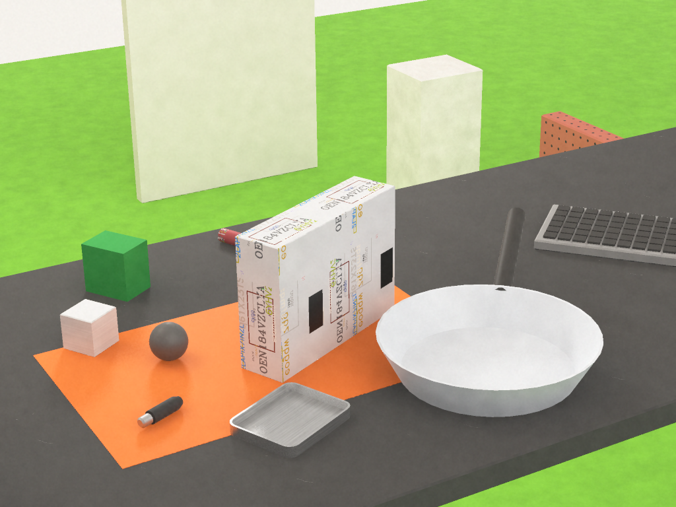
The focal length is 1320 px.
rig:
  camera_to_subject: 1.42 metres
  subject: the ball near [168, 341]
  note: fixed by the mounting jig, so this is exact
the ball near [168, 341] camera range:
1.42 metres
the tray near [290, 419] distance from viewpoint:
1.33 metres
